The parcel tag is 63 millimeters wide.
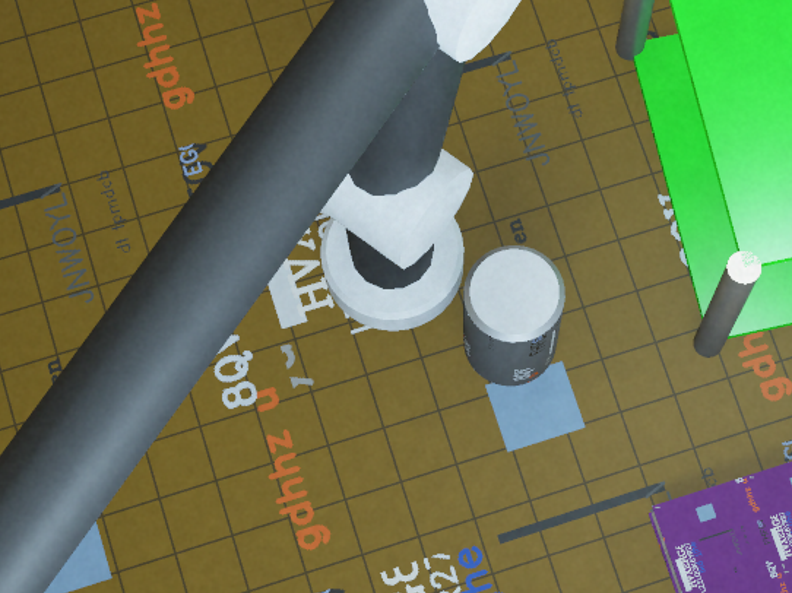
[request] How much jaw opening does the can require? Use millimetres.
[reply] 63
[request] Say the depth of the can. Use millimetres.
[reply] 1178
